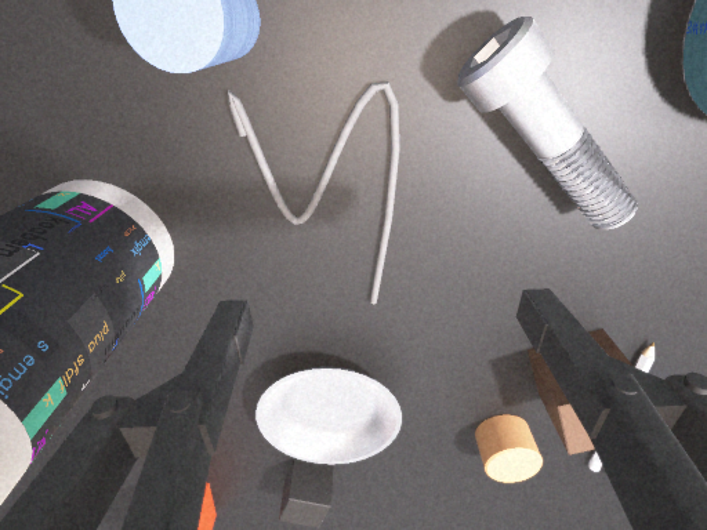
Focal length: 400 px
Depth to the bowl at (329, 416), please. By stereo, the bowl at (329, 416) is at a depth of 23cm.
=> 23cm
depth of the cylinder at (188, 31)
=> 9.7cm
